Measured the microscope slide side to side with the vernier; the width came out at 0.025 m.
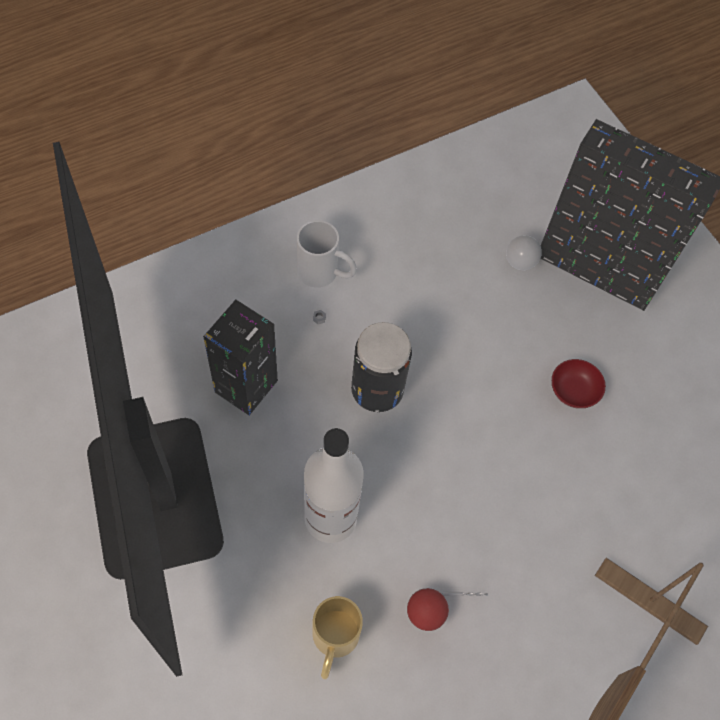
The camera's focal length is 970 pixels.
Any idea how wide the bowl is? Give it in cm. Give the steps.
Depth ≈ 149.4 cm
Edge pixels: (552, 384), (605, 384)
Apparent span = 605 − 552 = 53 px
True span = depth × apparent span / focal length = 149.4 × 53 / 970 = 8.2 cm
